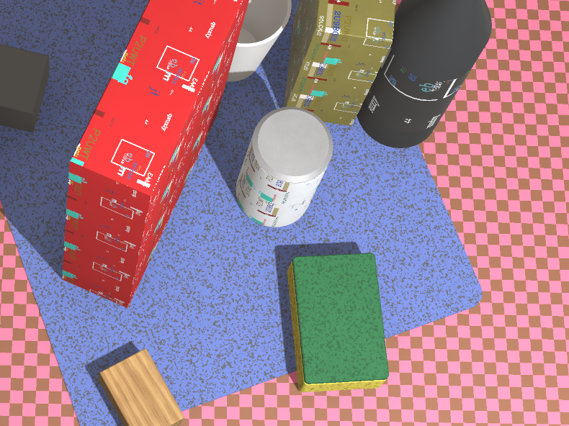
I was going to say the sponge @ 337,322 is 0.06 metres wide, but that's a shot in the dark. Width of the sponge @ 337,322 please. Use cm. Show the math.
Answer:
Depth ~ 137.5 cm
Edges: (293, 326), (382, 317)
Span in the image = sqrt((382 - 293)**2 + (326 - 317)**2) = 89 px
Focal length ~ 1660 px
Actual span = depth * span in the image / focal length = 137.5 * 89 / 1660 = 7.4 cm
